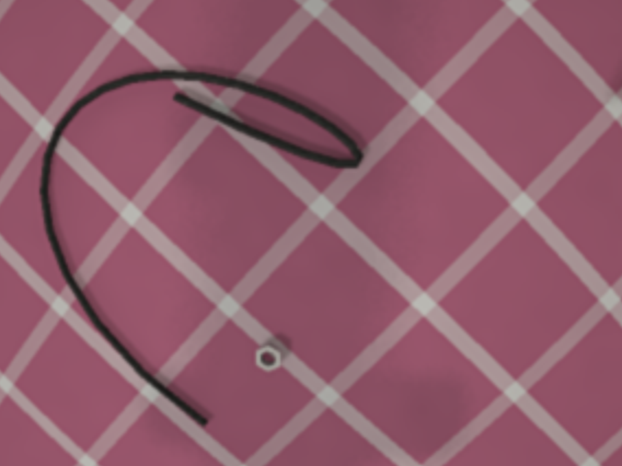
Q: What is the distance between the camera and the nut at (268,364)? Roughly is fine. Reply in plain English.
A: The distance between the lens and the nut at (268,364) is 24 centimetres.
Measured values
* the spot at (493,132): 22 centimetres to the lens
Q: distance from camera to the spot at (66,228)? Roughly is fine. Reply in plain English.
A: The spot at (66,228) sits 24 centimetres from the camera.
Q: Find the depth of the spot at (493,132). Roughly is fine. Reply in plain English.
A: The scene depth at the spot at (493,132) is 22 centimetres.
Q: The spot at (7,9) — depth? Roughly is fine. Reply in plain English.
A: Measured from the camera, the spot at (7,9) is 23 centimetres away.
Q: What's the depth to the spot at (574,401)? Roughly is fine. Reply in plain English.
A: The spot at (574,401) has a depth from the camera of 23 centimetres.
